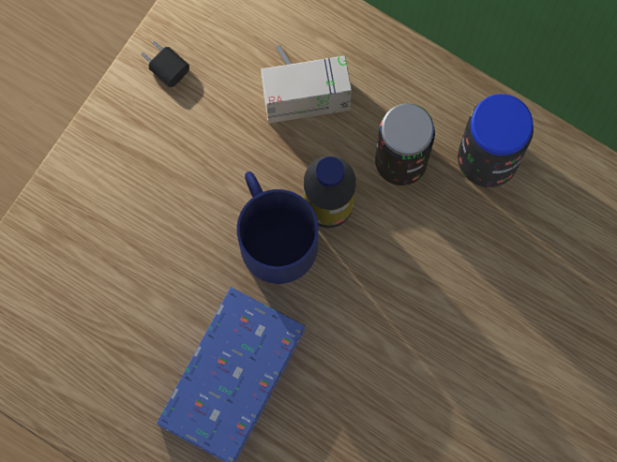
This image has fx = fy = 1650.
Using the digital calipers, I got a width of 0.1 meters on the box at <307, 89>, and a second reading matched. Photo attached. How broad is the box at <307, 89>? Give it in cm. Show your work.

Physical size ~ 10.0 cm (as stated)
There's nothing to calculate: the width is 10.0 cm.
